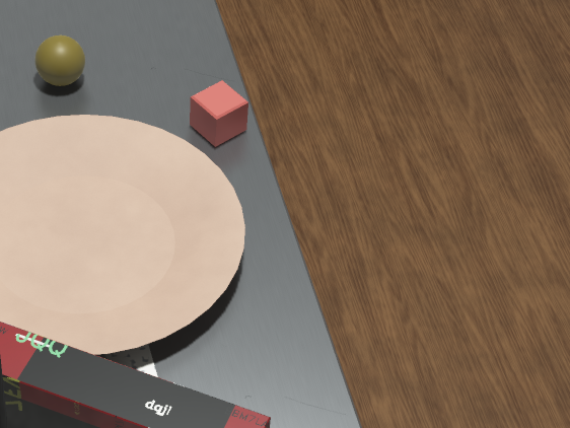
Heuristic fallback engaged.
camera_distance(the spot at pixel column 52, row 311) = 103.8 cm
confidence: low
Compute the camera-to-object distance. Around 108.6 cm
